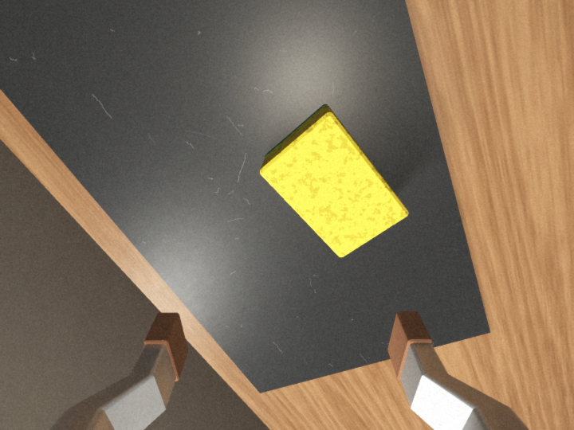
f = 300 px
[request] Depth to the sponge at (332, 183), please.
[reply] ~20.6 centimetres
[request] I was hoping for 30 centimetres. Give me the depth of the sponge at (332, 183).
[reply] ~20.6 centimetres
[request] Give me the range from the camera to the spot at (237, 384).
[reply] ~38 centimetres
